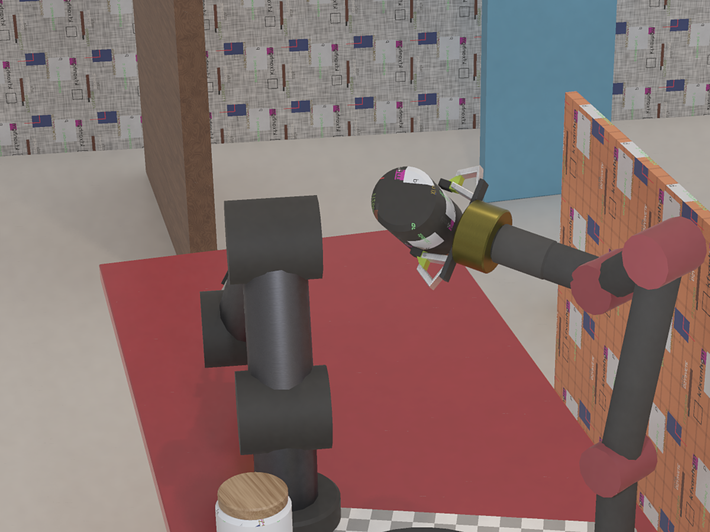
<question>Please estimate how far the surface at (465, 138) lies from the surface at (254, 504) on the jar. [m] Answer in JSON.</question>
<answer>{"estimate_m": 3.13}</answer>
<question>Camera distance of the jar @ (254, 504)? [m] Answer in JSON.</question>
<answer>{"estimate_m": 1.85}</answer>
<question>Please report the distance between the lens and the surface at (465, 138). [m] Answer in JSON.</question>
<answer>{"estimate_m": 4.88}</answer>
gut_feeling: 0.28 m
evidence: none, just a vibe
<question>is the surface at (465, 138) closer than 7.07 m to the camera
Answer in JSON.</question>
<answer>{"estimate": true}</answer>
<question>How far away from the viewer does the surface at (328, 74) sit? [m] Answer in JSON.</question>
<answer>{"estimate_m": 4.83}</answer>
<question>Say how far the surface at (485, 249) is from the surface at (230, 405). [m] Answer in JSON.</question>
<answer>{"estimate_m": 0.55}</answer>
